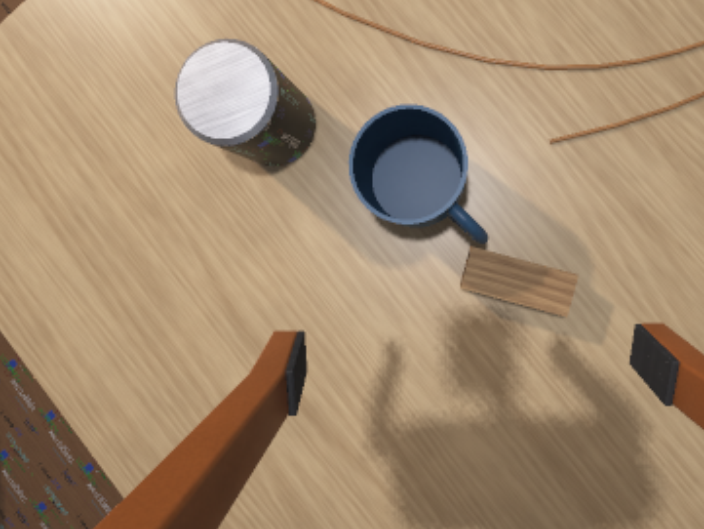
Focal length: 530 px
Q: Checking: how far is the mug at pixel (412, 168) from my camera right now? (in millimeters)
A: About 449 mm
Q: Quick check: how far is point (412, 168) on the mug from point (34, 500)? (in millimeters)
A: About 1451 mm
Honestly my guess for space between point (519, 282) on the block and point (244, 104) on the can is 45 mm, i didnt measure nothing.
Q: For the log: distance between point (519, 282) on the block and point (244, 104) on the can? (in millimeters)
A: About 243 mm
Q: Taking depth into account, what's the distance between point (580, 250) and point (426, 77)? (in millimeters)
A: About 198 mm
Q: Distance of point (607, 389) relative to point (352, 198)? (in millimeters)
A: About 270 mm
